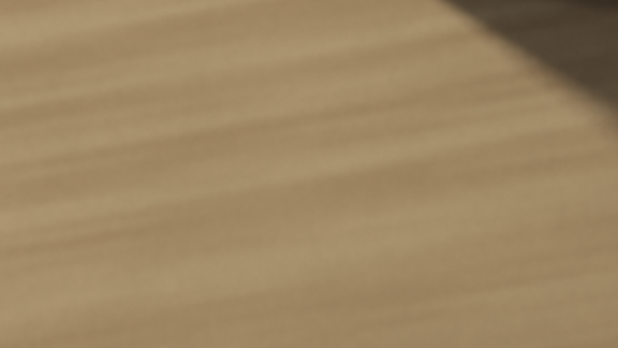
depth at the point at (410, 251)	663 mm
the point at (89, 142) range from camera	666 mm
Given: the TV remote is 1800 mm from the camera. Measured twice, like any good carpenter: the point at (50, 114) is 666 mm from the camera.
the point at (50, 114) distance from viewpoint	666 mm
